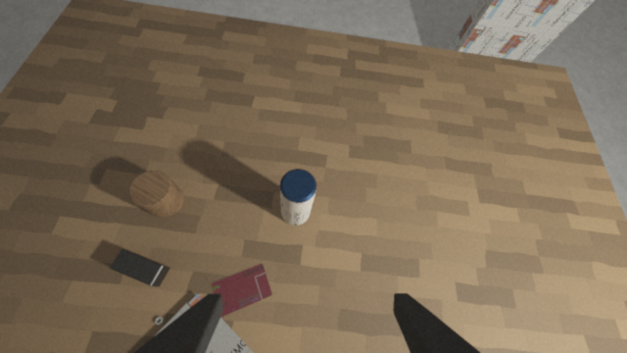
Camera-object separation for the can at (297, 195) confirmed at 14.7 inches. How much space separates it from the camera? Based on your figure, 14.7 inches.
